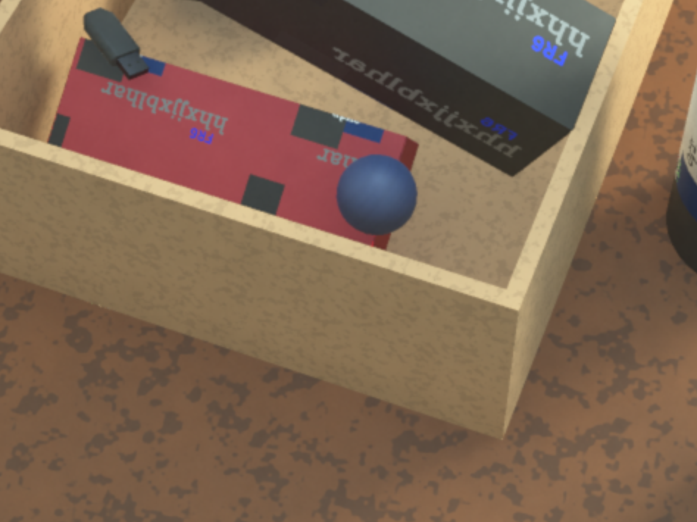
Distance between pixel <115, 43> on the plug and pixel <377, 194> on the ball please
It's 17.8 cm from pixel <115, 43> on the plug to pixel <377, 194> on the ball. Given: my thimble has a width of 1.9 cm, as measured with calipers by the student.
17.8 cm
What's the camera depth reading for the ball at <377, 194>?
102.2 cm
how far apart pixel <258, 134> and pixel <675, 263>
25.1 cm
